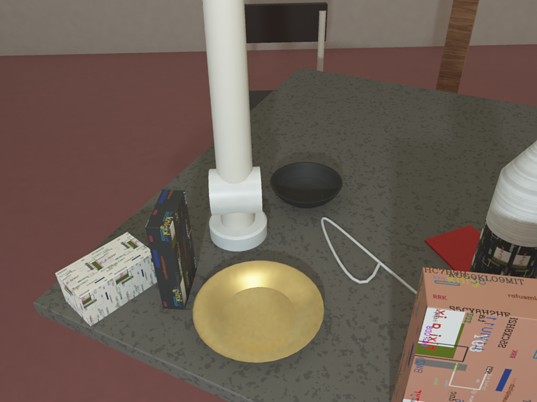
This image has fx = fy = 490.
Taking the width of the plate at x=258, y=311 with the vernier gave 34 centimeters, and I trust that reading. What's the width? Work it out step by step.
Physical size = 34.0 cm, as given
So the width is 34.0 cm.
